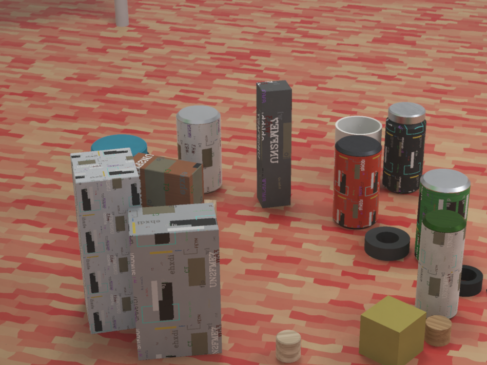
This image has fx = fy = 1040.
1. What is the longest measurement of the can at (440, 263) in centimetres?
13.1 cm.
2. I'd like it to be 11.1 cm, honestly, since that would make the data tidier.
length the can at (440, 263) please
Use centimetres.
13.1 cm.
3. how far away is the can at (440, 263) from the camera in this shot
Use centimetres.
124.5 cm.
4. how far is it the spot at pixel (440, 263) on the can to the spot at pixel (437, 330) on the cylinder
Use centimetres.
8.1 cm.
